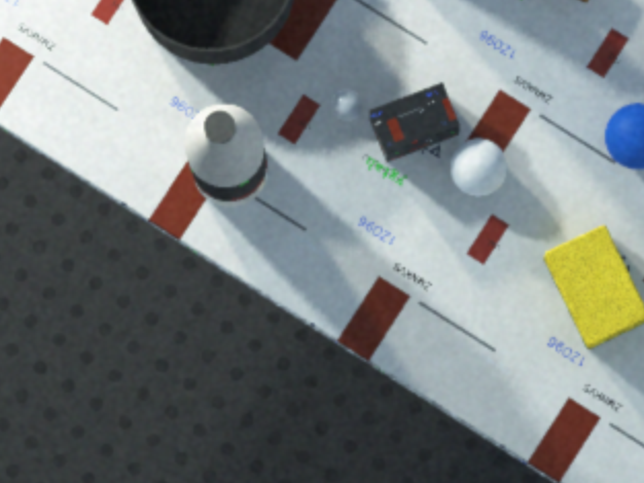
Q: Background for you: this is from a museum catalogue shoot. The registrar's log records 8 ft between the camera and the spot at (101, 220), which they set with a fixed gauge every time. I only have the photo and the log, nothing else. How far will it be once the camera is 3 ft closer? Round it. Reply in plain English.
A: It works out to 5 ft.
